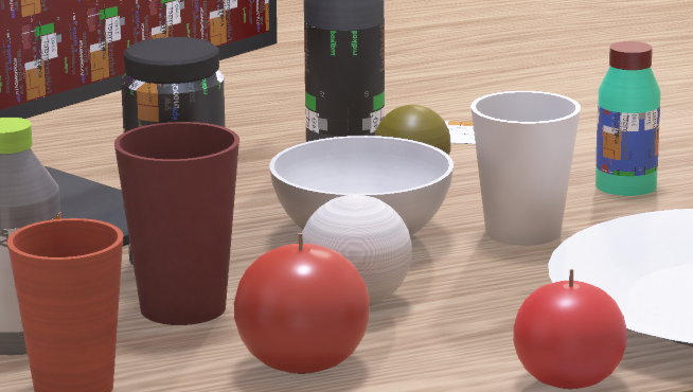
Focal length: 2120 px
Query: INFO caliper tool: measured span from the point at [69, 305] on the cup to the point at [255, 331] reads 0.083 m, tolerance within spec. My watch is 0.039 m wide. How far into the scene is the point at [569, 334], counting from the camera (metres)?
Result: Depth: 0.899 m.
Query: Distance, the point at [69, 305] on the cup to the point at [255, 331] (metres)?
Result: Using the given value, 0.083 m.
